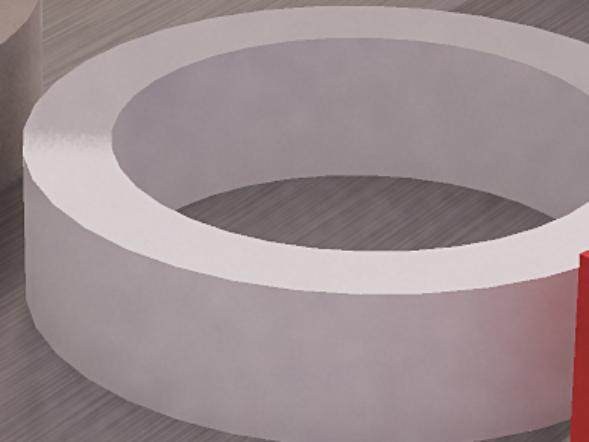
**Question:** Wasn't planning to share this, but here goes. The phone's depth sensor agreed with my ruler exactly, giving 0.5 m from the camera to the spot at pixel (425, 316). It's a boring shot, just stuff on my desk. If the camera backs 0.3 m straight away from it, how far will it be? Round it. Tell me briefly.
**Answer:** It works out to 0.8 m.

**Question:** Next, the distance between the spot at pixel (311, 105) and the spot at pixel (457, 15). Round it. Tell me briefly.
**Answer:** The distance from the spot at pixel (311, 105) to the spot at pixel (457, 15) is 0.03 m.

